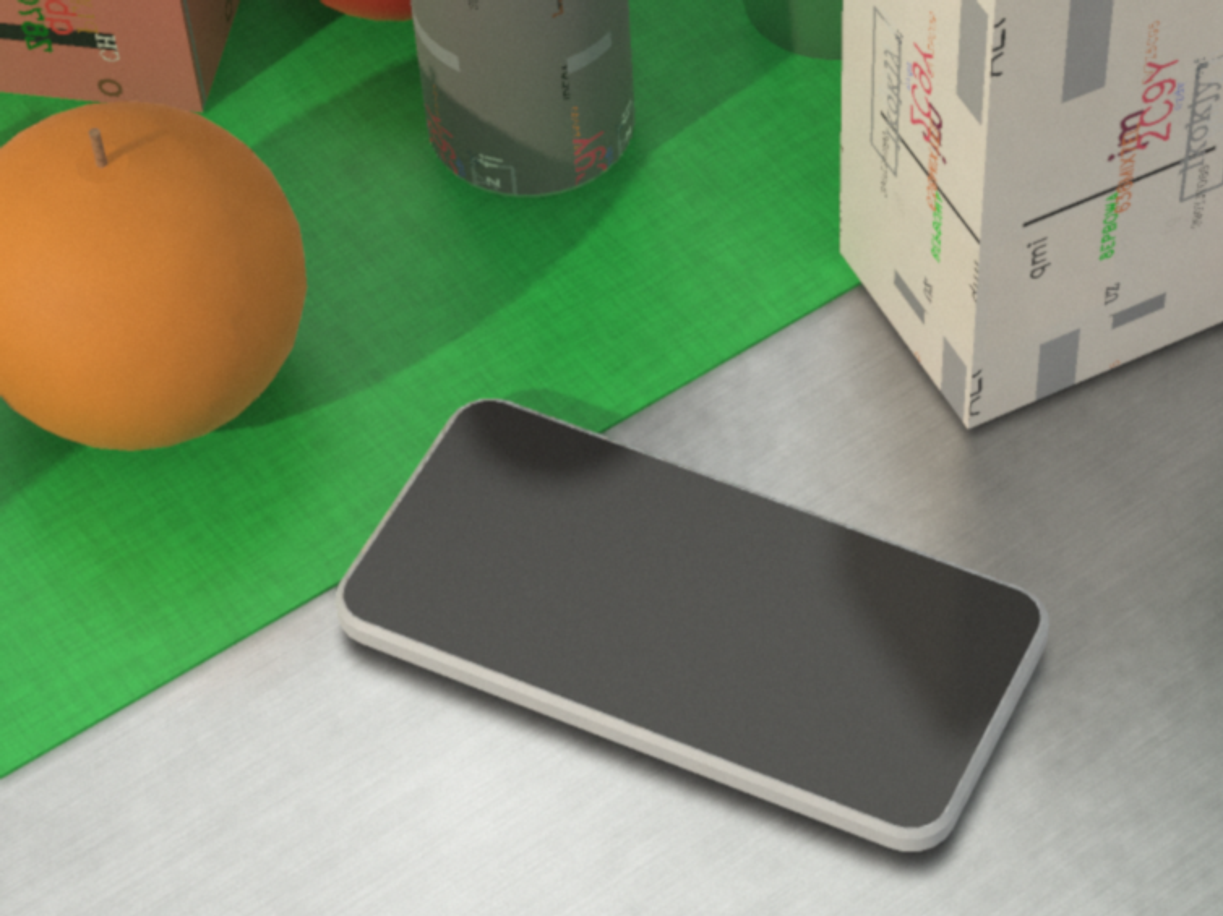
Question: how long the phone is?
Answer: 15.3 centimetres

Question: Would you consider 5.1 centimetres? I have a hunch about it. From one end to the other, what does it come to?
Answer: 15.3 centimetres

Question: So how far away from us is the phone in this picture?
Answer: 77.4 centimetres

